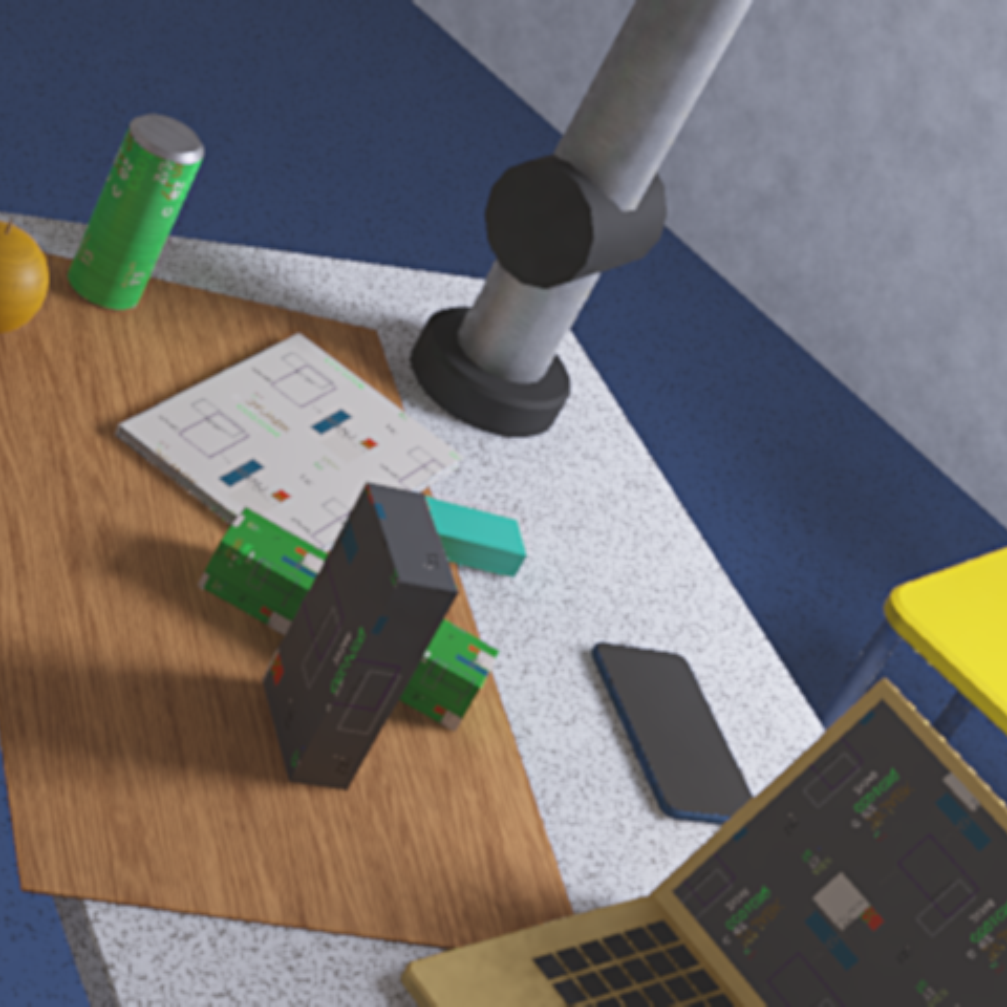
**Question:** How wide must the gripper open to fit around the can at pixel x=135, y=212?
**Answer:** 0.05 meters

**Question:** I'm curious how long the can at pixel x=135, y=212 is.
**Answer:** 0.14 meters

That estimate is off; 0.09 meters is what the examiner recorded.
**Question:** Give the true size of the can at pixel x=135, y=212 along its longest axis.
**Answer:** 0.09 meters

